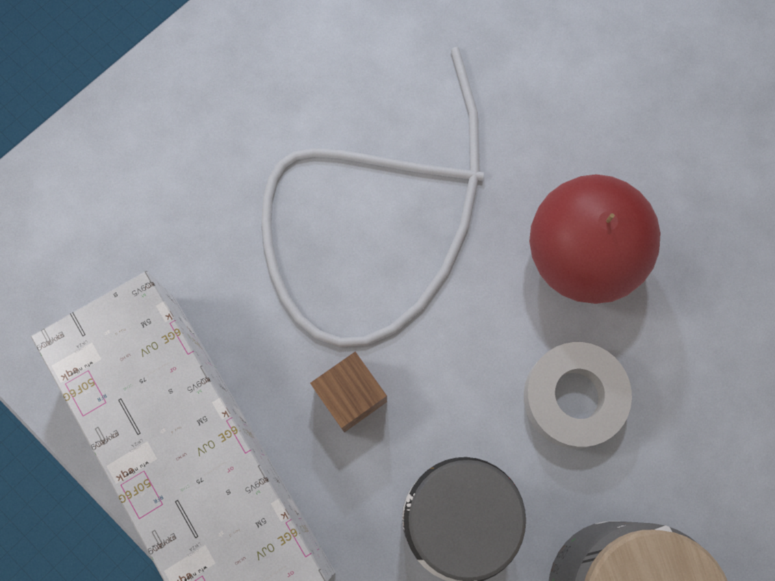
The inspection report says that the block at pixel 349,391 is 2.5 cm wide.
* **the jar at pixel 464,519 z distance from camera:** 34.4 cm
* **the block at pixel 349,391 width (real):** 2.5 cm
